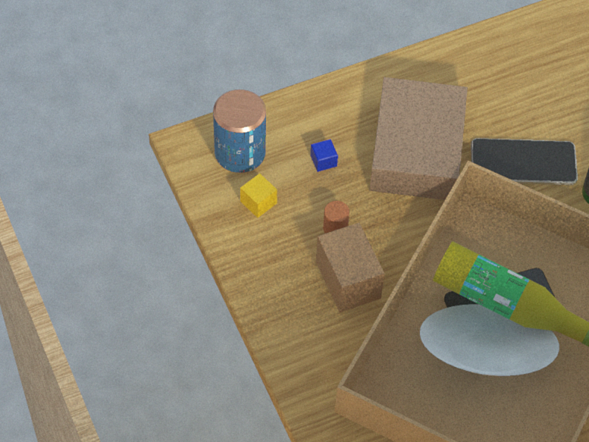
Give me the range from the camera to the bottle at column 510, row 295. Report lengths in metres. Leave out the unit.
2.12

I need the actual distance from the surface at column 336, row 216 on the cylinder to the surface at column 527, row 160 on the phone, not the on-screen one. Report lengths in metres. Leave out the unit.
0.31

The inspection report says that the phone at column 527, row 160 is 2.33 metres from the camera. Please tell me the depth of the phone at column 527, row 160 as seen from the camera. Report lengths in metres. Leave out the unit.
2.33

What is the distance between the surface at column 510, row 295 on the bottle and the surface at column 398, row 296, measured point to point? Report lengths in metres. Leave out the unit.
0.15

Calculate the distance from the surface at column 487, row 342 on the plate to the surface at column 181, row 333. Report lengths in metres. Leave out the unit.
1.18

